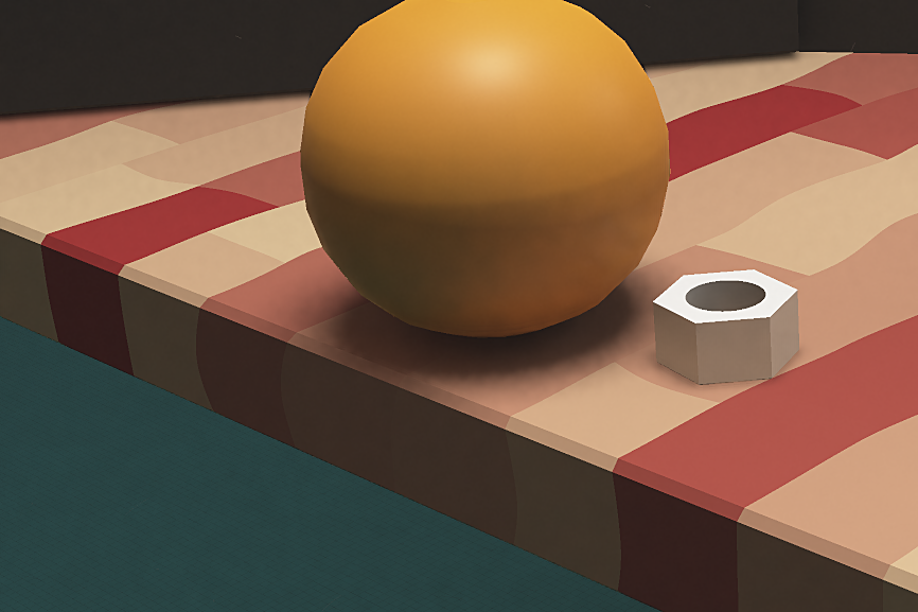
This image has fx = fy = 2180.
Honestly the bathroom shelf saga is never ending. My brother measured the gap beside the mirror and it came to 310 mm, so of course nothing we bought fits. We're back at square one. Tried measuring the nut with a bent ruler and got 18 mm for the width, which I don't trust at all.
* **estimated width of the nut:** 29 mm
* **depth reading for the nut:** 431 mm
